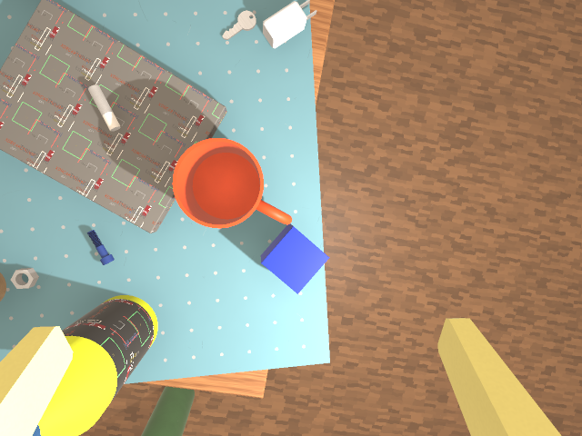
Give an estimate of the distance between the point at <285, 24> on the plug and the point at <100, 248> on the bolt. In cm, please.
29.8
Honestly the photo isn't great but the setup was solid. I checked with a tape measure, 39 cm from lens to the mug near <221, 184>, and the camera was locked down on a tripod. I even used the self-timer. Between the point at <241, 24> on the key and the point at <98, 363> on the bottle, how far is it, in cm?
34
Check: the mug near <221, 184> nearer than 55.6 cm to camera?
yes
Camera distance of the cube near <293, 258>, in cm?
35.7
